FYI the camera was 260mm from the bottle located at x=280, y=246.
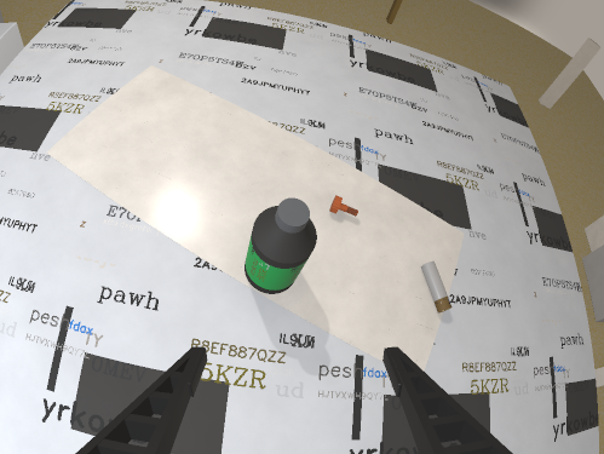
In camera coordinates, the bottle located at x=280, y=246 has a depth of 260mm.
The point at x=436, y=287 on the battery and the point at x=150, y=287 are 282mm apart.
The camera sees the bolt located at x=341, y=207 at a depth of 380mm.
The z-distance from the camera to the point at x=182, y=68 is 451mm.
